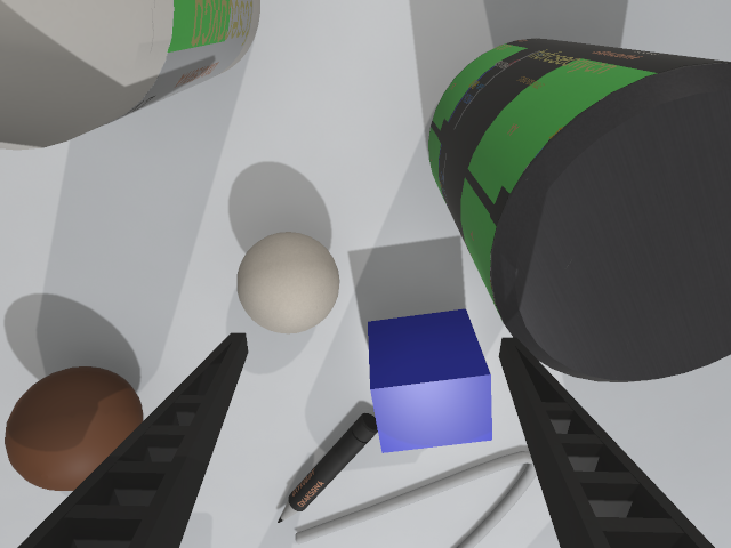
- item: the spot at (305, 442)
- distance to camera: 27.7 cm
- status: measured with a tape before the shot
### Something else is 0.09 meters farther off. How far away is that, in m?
0.367 meters

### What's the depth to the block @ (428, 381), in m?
about 0.193 meters

